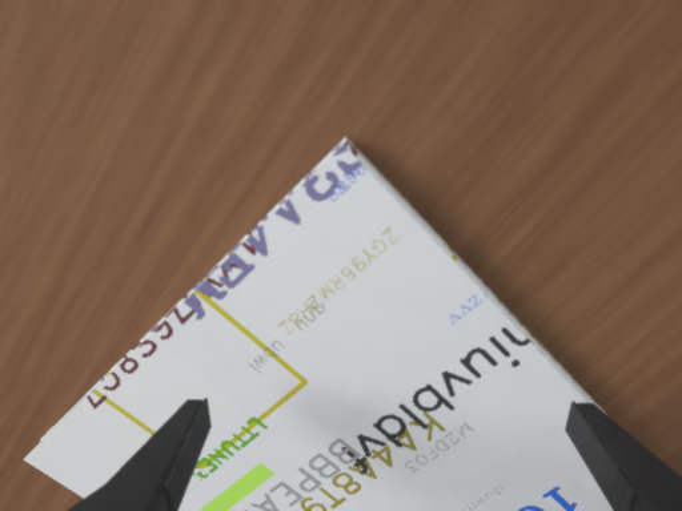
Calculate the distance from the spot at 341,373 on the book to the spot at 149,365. 5.8 cm
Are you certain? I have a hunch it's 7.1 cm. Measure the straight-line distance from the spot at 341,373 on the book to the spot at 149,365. 5.8 cm
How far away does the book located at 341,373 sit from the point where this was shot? 13.6 cm
